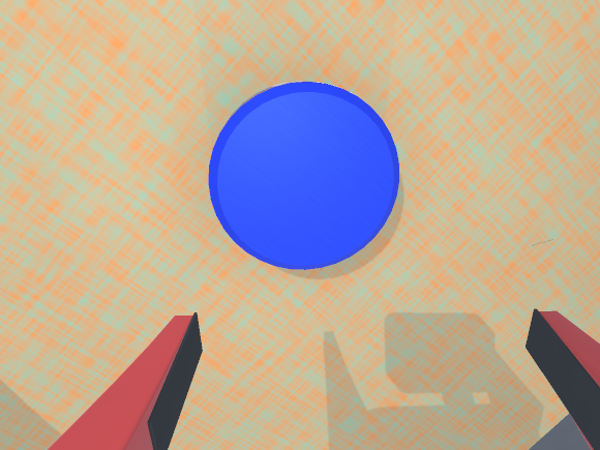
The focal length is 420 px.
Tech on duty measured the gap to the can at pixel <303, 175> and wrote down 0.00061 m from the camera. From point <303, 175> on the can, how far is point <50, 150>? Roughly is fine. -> 0.12 m
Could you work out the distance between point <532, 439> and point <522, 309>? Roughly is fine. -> 0.11 m
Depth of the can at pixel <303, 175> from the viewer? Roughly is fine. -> It looks closer to 0.18 m, so I'd double-check that 0.00061 m.
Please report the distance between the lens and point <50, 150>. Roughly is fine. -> 0.2 m
